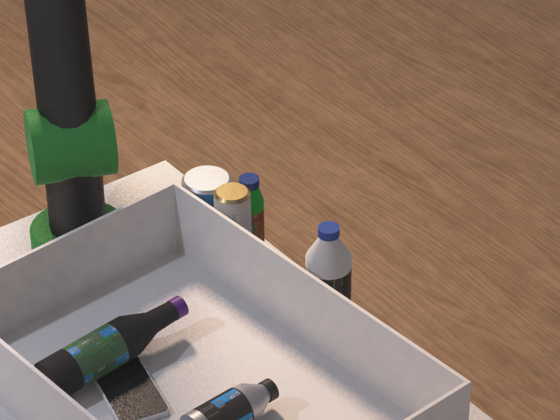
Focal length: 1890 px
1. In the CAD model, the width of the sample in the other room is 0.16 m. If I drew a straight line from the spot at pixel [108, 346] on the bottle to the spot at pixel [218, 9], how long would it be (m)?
2.79 m
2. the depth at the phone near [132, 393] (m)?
2.53 m
